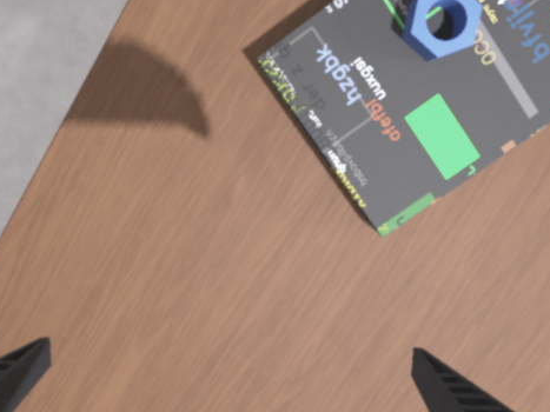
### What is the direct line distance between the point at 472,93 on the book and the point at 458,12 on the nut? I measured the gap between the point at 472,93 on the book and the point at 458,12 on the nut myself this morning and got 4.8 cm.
4.8 cm

